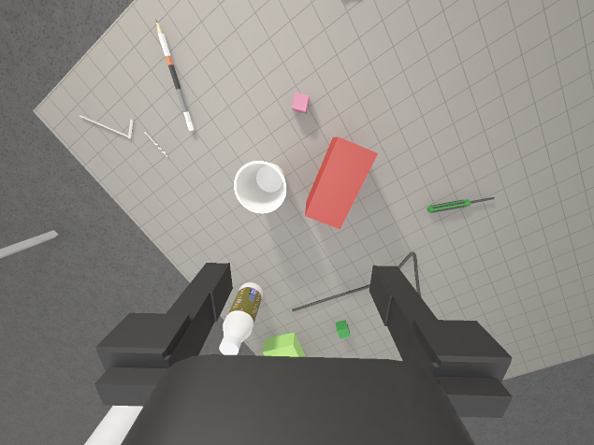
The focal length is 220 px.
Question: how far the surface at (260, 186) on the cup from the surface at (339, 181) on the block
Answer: about 14.7 cm

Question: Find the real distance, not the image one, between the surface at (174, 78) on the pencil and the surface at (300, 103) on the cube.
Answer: about 19.2 cm

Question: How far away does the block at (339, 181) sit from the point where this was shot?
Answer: about 29.4 cm

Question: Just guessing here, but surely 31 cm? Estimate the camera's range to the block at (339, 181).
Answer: about 29.4 cm

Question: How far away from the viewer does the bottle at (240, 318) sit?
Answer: about 36.9 cm

